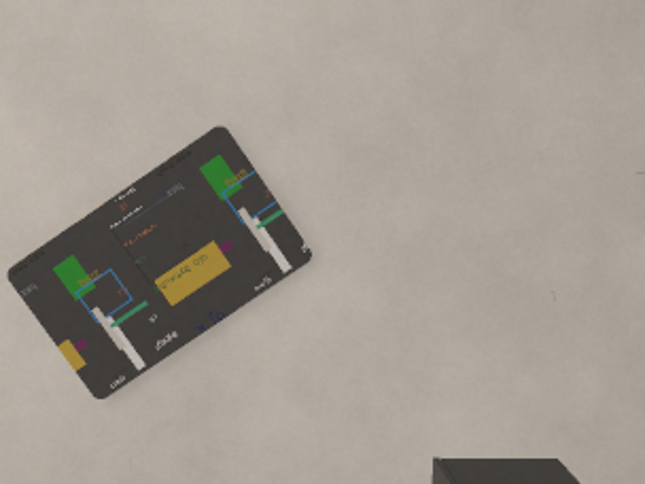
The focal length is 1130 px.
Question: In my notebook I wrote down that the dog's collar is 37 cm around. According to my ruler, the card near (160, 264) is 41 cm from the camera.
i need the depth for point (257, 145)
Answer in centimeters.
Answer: ~40.8 cm

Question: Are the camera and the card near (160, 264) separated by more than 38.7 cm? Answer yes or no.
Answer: yes

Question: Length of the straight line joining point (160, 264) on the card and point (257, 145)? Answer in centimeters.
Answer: ~5.6 cm

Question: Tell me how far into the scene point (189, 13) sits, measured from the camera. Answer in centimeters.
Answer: ~39.3 cm

